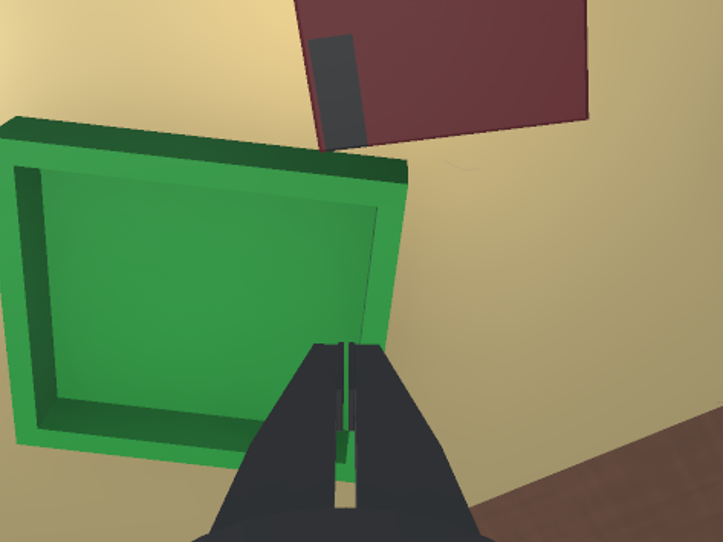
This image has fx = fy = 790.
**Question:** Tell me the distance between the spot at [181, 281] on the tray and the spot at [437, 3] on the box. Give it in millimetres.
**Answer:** 126

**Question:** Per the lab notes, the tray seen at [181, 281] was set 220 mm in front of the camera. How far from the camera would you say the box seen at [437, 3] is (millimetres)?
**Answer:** 138

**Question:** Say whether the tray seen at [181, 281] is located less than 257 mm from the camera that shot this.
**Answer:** yes

